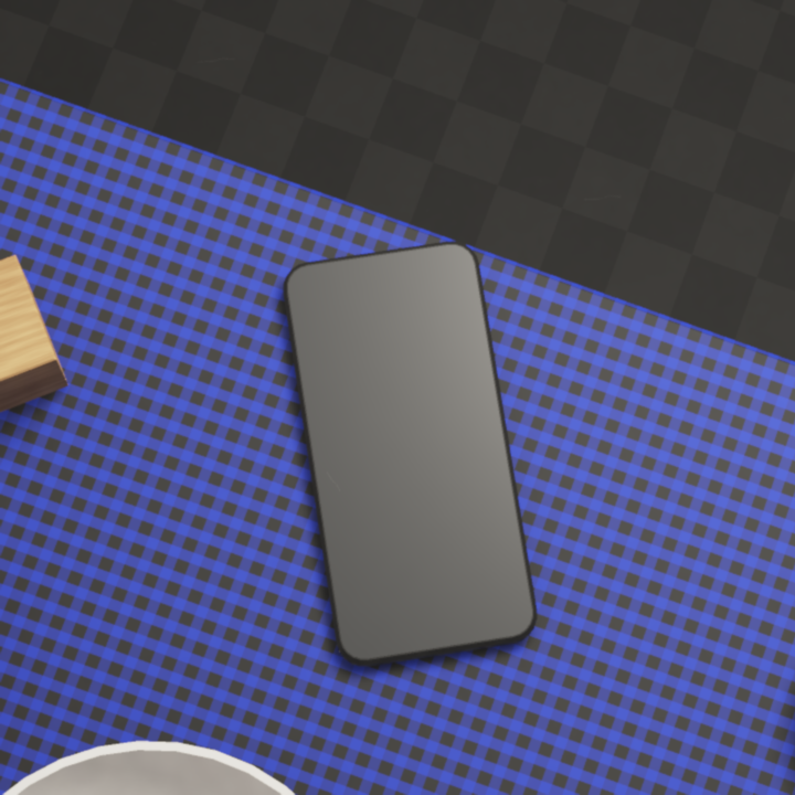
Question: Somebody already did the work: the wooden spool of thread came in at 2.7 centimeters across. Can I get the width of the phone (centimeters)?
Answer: 7.5

